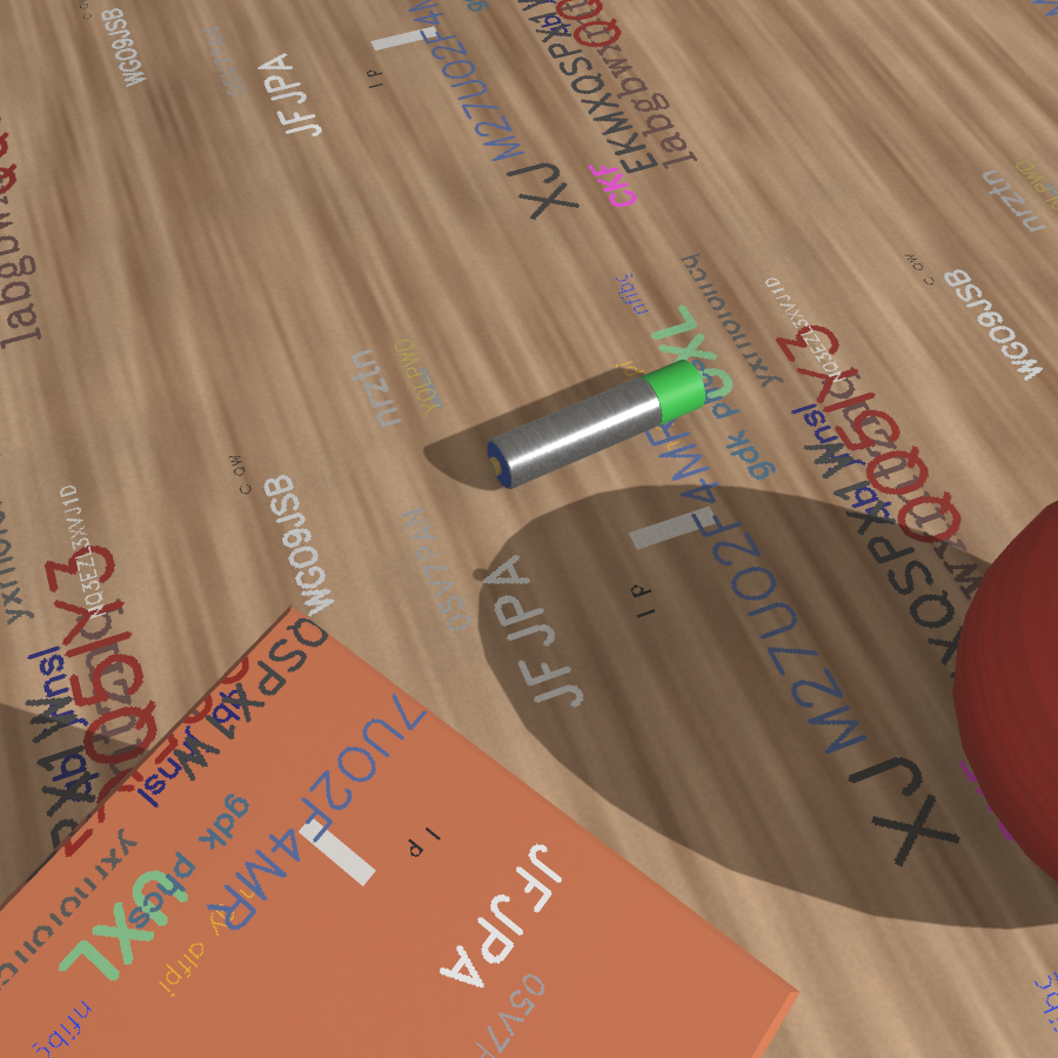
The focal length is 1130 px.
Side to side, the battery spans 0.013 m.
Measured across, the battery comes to 0.013 m.
